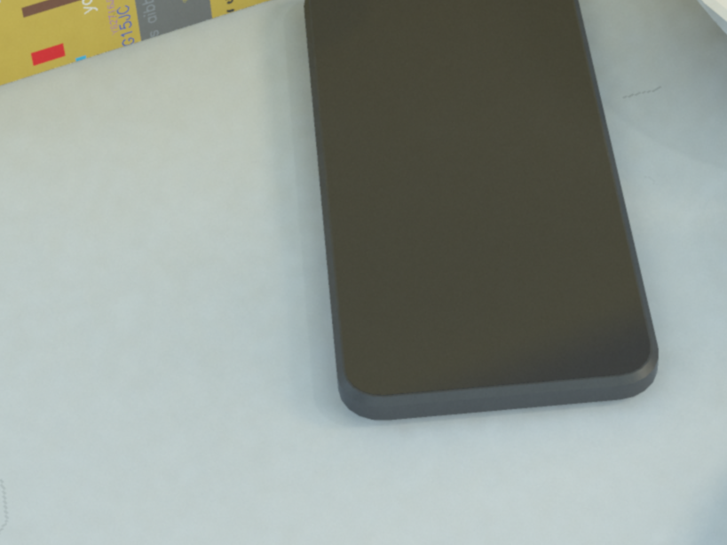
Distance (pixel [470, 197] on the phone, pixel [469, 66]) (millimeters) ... 49
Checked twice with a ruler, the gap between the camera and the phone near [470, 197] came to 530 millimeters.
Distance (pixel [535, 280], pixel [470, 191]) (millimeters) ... 34
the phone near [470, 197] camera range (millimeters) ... 530
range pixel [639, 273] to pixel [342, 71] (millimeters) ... 104
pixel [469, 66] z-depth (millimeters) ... 564
